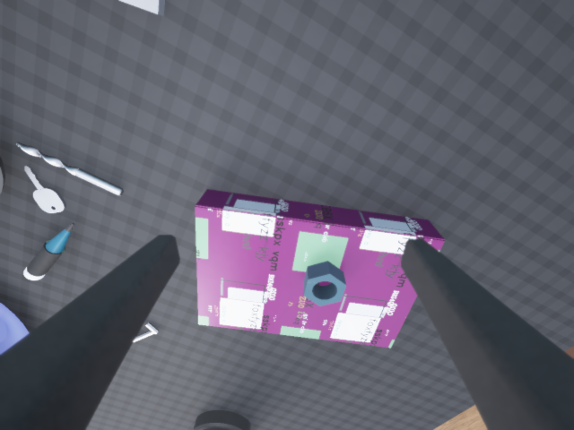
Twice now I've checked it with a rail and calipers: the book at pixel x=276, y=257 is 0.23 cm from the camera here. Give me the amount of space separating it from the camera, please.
That 0.23 cm doesn't fit this picture. I'd estimate 0.235m.

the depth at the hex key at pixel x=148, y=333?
The hex key at pixel x=148, y=333 sits about 0.333m away.

